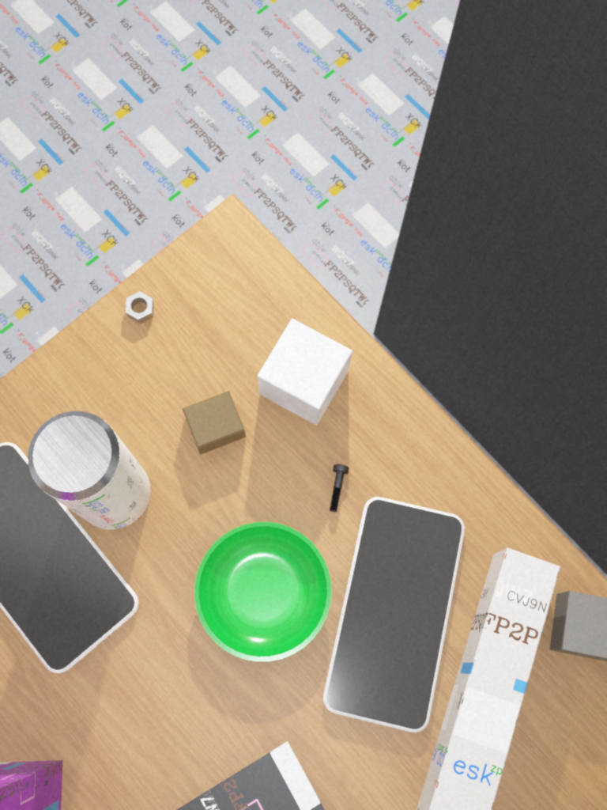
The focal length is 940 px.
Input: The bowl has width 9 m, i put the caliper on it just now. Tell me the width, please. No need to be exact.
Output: About 9 cm, going by the photo. Is 9 m a typo?
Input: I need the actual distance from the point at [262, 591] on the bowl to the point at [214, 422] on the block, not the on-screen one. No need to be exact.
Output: About 12 cm apart.
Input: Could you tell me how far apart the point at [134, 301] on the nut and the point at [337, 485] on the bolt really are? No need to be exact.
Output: roughly 20 cm
